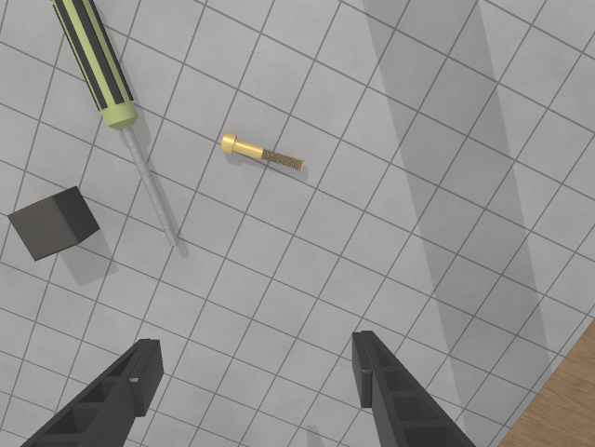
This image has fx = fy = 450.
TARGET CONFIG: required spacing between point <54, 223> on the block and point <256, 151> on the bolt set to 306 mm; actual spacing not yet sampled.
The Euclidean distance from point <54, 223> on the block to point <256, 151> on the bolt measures 95 mm.
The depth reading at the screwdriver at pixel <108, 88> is 193 mm.
